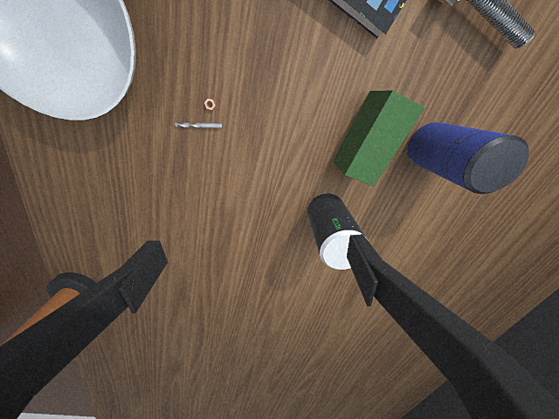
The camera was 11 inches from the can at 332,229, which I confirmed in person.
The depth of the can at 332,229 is 11 inches.
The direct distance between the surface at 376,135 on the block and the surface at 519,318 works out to 27 inches.
